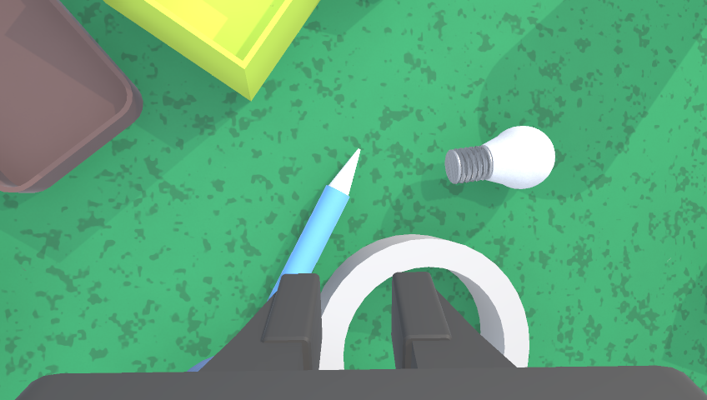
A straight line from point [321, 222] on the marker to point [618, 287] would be 17 centimetres long.
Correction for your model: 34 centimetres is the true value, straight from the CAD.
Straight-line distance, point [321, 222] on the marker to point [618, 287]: 34 centimetres.
